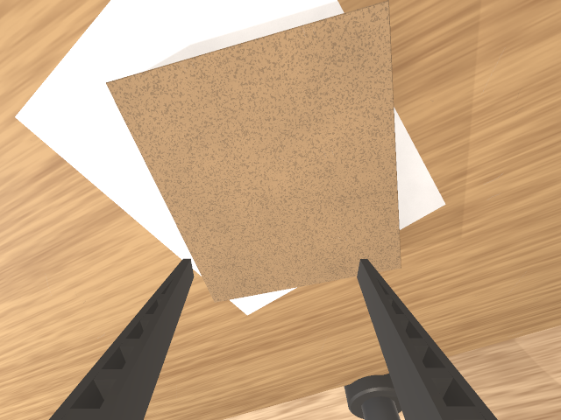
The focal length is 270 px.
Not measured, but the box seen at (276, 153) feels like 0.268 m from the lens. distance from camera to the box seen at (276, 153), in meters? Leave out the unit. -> 0.216
